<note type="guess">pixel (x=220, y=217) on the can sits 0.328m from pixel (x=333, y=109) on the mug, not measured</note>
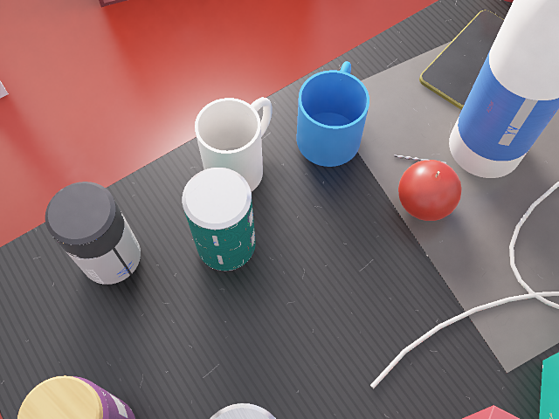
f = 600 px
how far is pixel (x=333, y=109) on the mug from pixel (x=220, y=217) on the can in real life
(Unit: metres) 0.257
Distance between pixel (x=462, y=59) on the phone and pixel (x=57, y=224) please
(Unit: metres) 0.539
